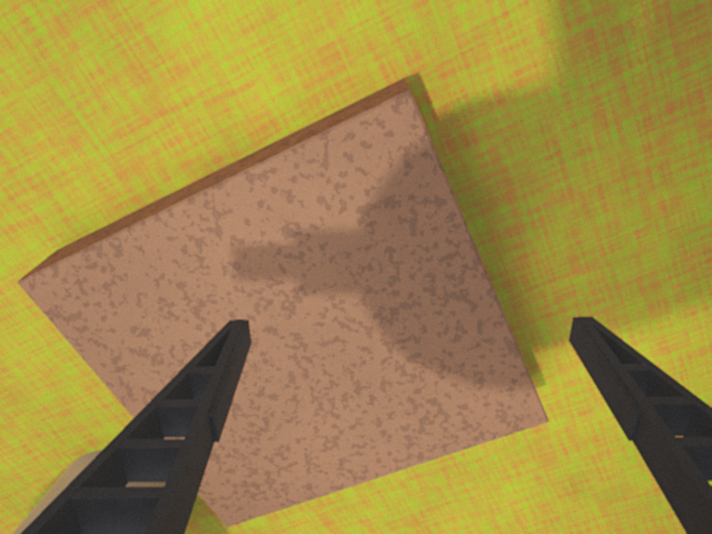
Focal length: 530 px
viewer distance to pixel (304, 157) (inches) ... 6.2
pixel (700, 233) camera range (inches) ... 7.7
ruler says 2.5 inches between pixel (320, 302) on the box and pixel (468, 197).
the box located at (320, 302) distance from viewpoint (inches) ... 7
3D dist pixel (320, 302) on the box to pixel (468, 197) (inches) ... 2.5
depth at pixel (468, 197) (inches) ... 7.4
